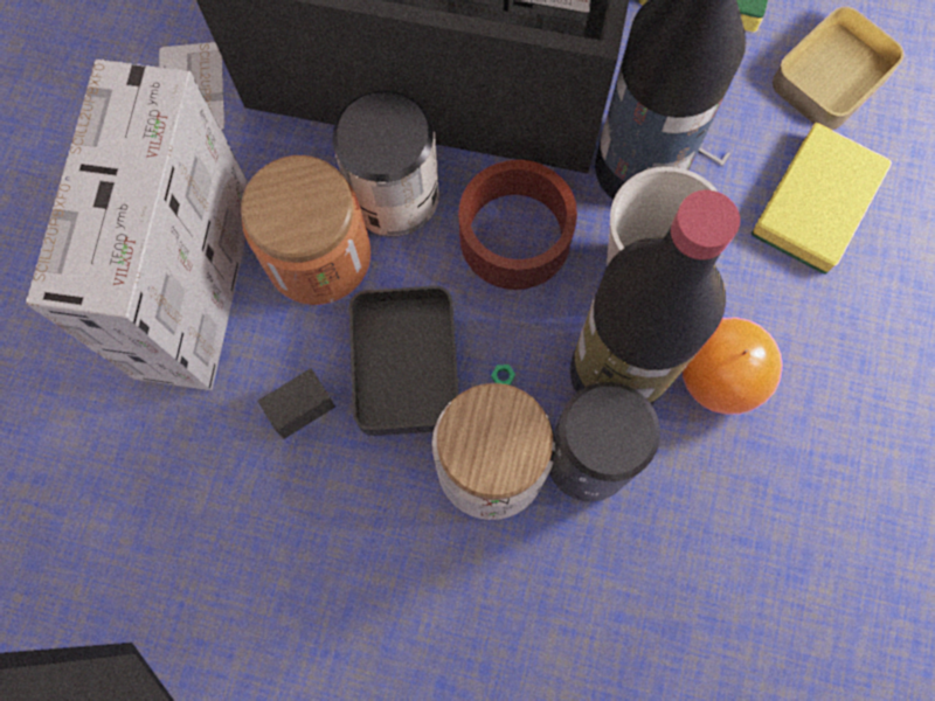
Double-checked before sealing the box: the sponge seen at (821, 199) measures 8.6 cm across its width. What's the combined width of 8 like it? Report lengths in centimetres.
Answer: That comes to 68.8 cm.
